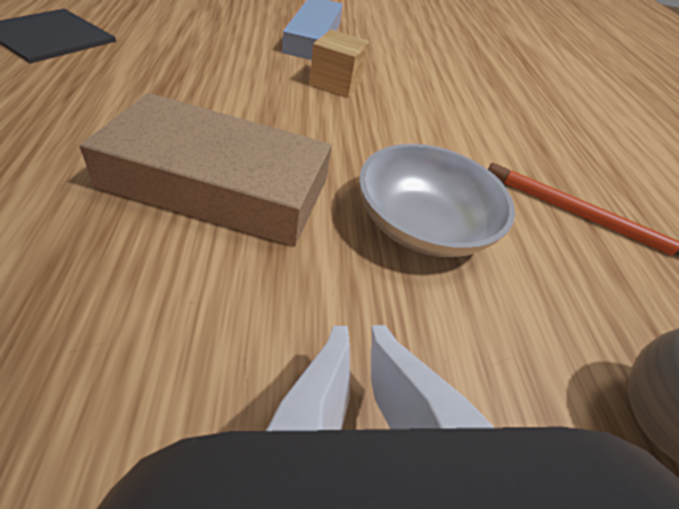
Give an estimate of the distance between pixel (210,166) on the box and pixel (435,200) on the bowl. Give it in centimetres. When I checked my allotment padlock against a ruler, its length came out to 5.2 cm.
13.1
